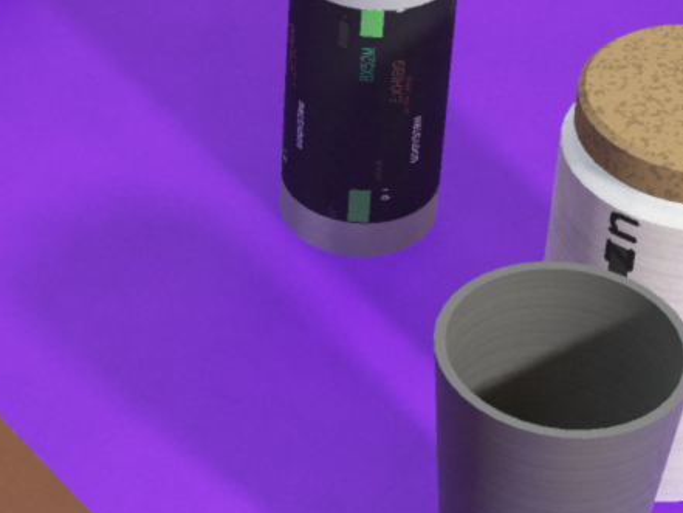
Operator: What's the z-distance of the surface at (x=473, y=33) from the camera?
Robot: About 104.3 centimeters.
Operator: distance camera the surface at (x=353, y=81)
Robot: About 89.2 centimeters.
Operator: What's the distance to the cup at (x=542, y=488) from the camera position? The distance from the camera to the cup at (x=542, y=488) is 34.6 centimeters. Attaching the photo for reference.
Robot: 34.6 centimeters.
